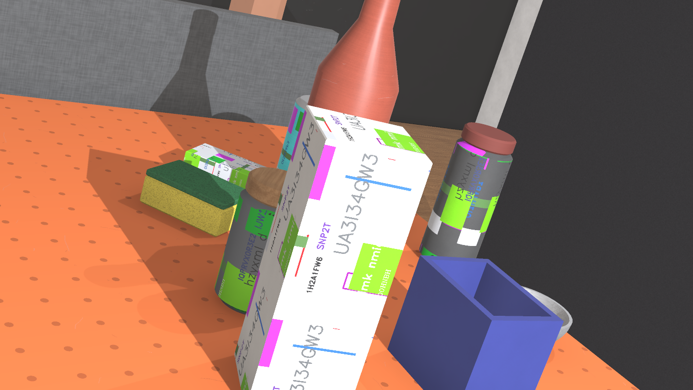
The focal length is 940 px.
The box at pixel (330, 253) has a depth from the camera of 24 in.
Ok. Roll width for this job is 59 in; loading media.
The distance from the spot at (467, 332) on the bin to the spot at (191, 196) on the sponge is 13 in.
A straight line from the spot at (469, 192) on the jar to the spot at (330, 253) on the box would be 15 in long.
